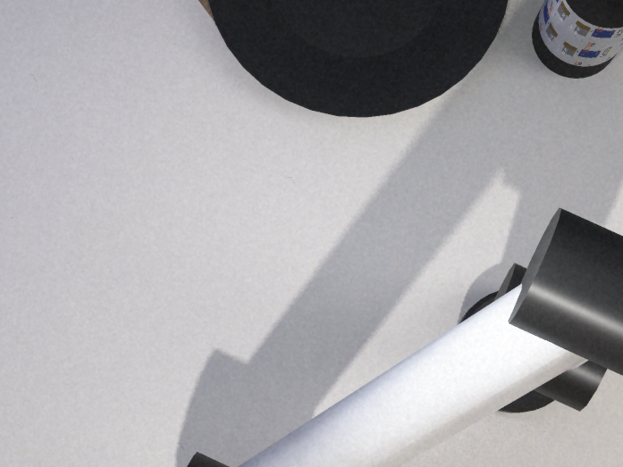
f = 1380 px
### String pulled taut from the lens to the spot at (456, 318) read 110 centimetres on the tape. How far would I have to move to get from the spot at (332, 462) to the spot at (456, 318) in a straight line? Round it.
25 centimetres

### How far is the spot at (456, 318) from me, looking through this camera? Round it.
110 centimetres

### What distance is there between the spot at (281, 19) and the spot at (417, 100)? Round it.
13 centimetres

